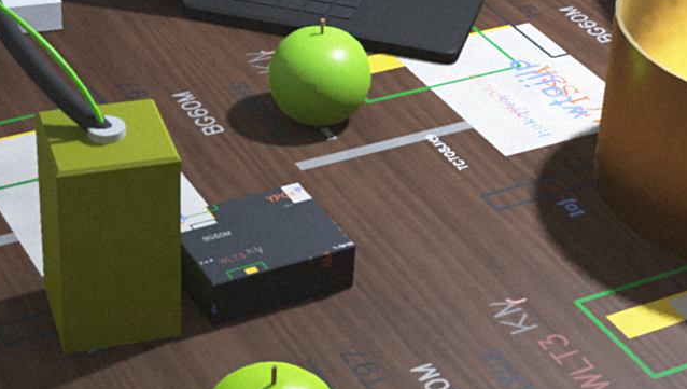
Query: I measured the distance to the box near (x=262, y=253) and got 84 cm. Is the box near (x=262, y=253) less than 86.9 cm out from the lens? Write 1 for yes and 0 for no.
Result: 1
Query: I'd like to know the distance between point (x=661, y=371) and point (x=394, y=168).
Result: It comes to 21.2 cm.
